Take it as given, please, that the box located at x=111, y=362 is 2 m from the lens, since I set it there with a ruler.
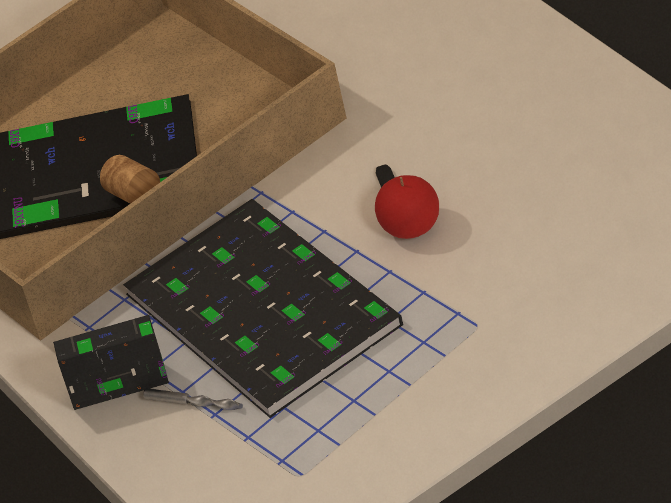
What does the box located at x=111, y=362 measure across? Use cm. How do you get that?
Depth = 200.0 cm (from the question)
Edge pixels: (62, 376), (159, 348)
Apparent size = sqrt((159 - 62)^2 + (376 - 348)^2) = 101 px
Focal length ≈ 2930 px
Actual size = depth * apparent size / focal length = 200.0 * 101 / 2930 = 6.9 cm
